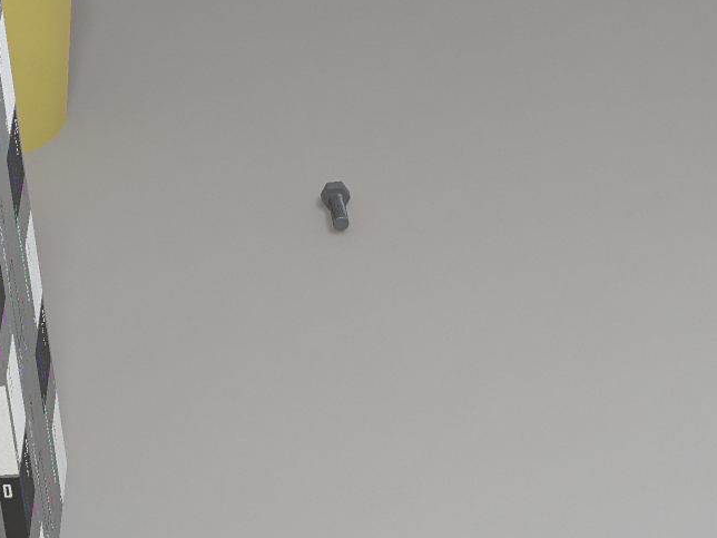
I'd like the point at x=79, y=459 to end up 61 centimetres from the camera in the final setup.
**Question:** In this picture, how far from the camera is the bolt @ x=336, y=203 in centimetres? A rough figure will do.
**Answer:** ~90 centimetres

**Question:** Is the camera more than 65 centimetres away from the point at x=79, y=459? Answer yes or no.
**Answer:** Yes

